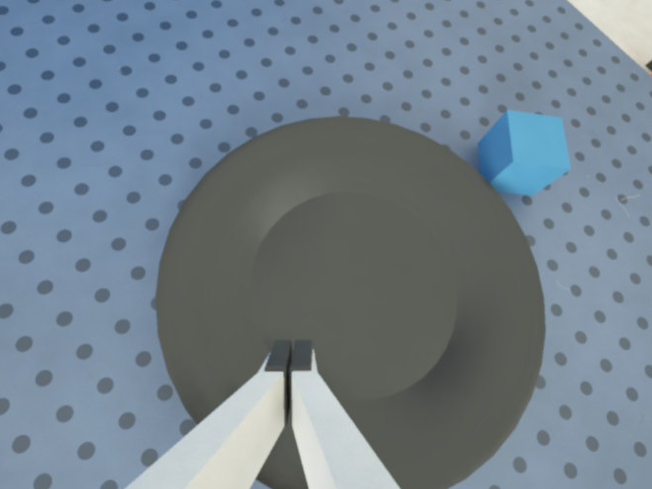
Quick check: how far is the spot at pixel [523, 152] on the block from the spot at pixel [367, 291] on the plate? about 12 centimetres
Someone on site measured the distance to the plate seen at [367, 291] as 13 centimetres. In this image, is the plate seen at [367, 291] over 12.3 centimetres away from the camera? yes
